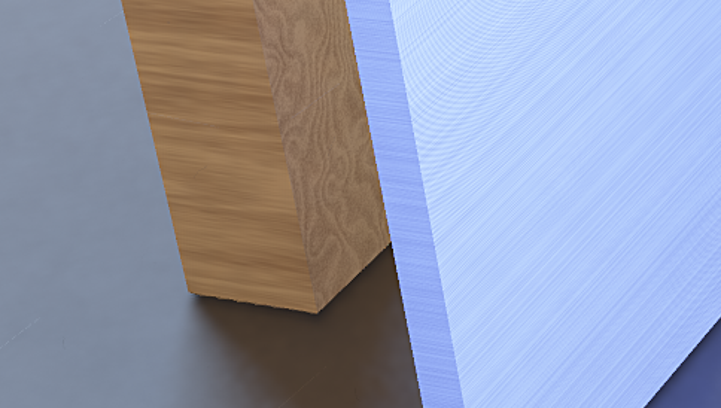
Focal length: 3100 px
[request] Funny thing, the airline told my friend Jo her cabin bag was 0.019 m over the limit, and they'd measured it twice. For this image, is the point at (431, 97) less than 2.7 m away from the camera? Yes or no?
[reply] Yes
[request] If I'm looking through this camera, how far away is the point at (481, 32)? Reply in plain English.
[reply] Relative to the camera, the point at (481, 32) sits at a depth of 2.1 m.
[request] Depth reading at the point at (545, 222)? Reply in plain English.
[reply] The distance from the camera to the point at (545, 222) is 2.2 m.
